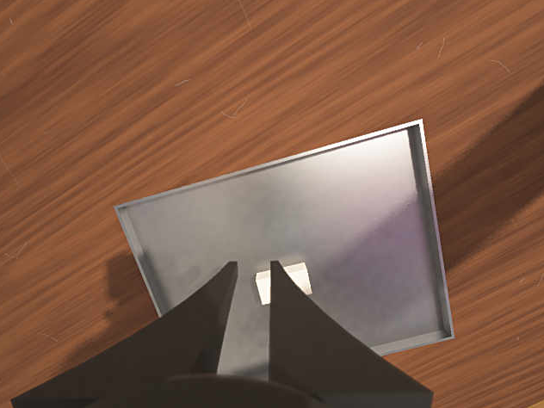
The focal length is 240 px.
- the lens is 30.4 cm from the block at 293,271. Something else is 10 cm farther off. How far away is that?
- That comes to 40.4 cm.
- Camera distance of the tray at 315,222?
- The camera is 31.2 cm from the tray at 315,222.
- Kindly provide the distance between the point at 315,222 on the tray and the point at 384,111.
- 16.1 cm
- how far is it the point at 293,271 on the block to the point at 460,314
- It comes to 26 cm.
